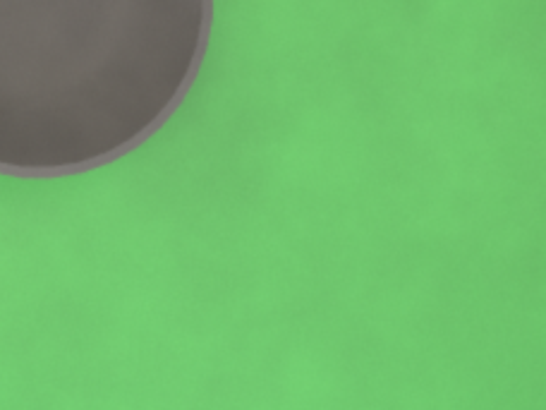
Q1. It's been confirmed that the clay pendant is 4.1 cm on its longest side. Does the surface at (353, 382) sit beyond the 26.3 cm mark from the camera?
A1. Yes.

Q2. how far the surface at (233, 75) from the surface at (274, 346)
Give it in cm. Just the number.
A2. 8.1

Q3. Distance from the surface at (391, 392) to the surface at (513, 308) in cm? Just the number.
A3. 4.7

